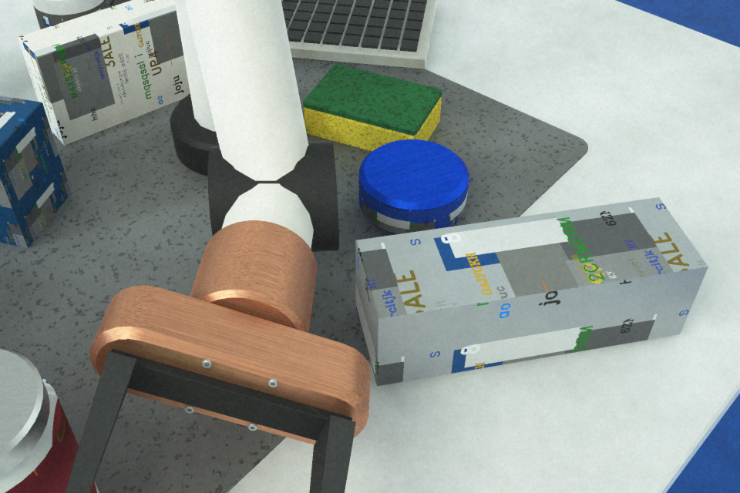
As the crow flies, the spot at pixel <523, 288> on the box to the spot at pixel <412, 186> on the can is 0.151 m.
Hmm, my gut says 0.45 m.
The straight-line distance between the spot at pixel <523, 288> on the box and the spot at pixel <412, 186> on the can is 0.151 m.
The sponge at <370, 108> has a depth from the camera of 0.691 m.
